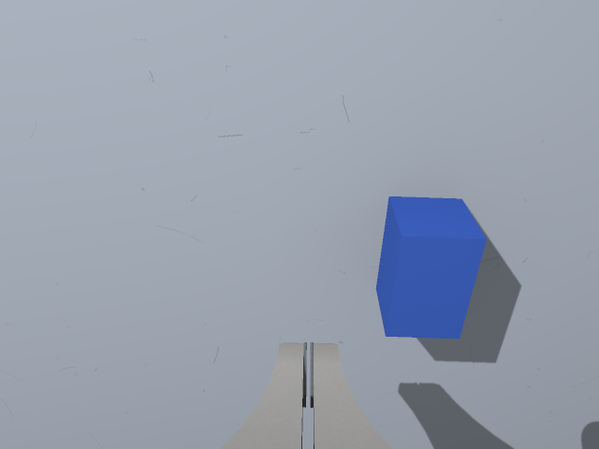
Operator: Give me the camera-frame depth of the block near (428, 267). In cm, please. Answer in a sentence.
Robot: The camera is separated from the block near (428, 267) by 13.5 centimetres.
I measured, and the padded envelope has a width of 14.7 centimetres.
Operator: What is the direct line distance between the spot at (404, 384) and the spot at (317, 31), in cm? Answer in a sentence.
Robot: The segment joining the spot at (404, 384) and the spot at (317, 31) has a length of 14 centimetres.
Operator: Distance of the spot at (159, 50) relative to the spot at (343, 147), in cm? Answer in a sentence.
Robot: Between the spot at (343, 147) and the spot at (159, 50), the distance is 5.8 centimetres.
